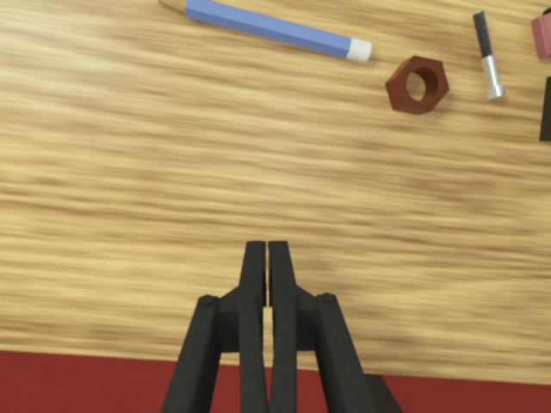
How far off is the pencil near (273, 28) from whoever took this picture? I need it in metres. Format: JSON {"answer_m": 0.175}
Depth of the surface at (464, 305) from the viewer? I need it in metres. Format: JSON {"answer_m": 0.214}
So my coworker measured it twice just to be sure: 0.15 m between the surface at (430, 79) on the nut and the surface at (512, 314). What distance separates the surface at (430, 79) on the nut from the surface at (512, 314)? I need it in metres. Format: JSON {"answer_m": 0.15}
